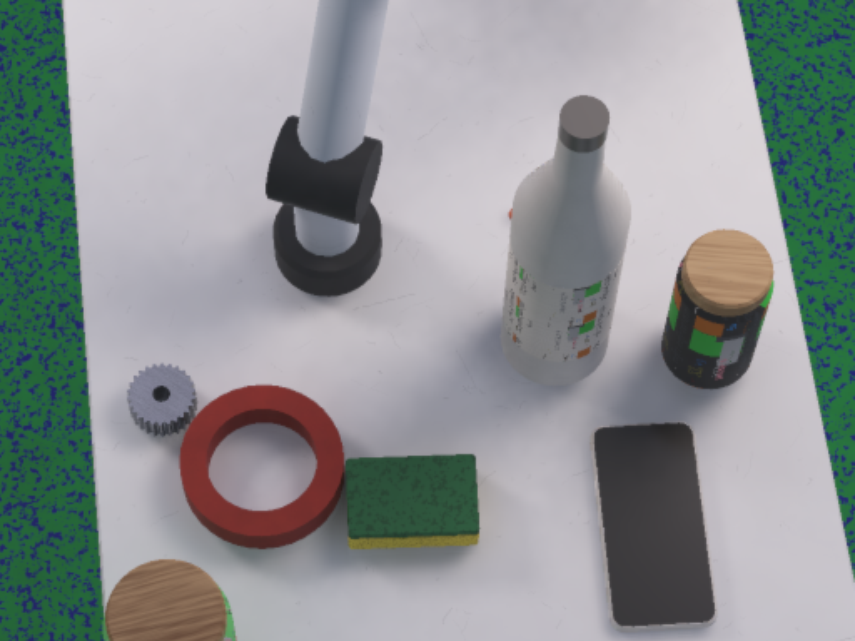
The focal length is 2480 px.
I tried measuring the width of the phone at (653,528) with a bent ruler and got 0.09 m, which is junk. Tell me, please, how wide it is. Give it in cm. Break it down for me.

Depth ≈ 168.6 cm
Endpoints: (599, 532), (705, 521)
Size in the image = √((705 - 599)² + (532 - 521)²) = 107 px
True size = depth · size in the image / focal length = 168.6 · 107 / 2480 = 7.3 cm
